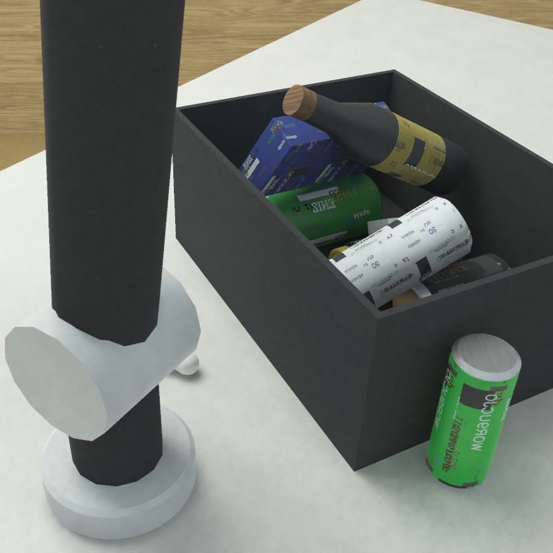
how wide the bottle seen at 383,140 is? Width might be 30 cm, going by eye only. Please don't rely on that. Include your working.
Distance from the camera ≈ 77.0 cm
Endpoints: (362, 163), (387, 110)
Size in the image = √((387 − 362)² + (163 − 110)²) = 59 px
Focal length ≈ 770 px
Actual size = distance from the camera × size in the image ÷ focal length = 77.0 × 59 ÷ 770 = 5.9 cm
